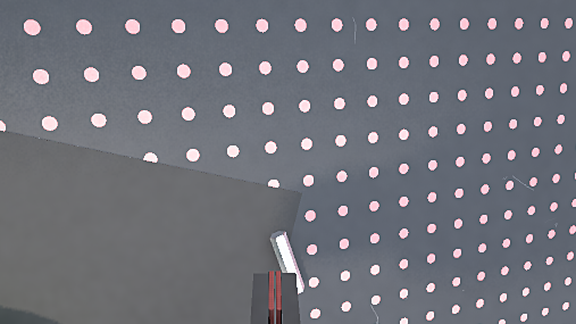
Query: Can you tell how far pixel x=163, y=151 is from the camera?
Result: I'd say 0.168 metres.
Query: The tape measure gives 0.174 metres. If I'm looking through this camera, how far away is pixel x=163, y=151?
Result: The answer is 0.174 metres.
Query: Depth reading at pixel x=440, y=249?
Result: It's 0.237 metres away.
